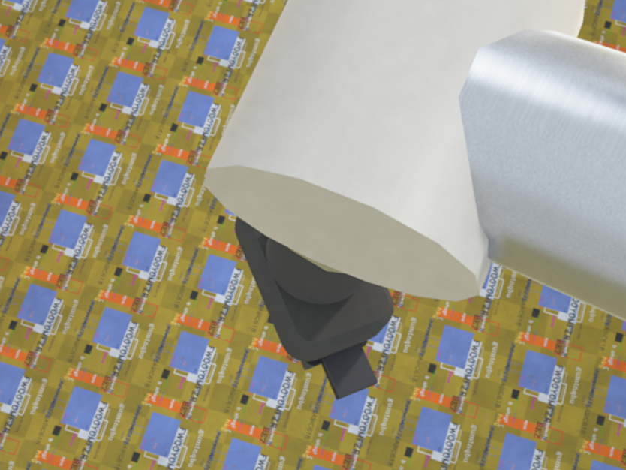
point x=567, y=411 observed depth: 143.1 centimeters.
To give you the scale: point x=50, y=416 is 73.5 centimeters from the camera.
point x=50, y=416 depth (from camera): 73.5 centimeters.
